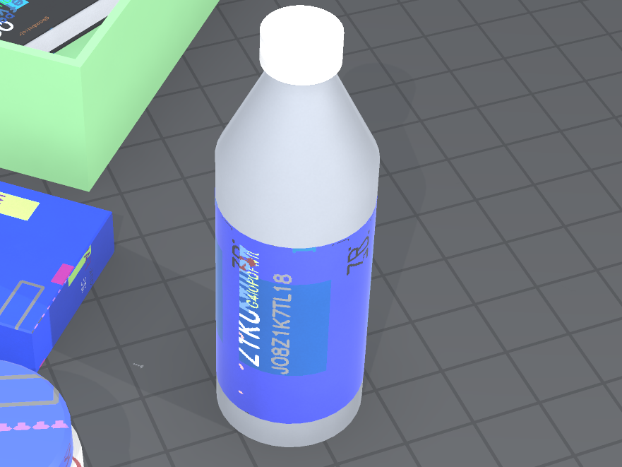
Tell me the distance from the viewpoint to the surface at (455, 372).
0.785 m.
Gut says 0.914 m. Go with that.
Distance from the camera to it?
0.785 m.
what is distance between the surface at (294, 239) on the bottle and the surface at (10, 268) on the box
0.171 m.
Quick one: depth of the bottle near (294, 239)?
0.67 m.
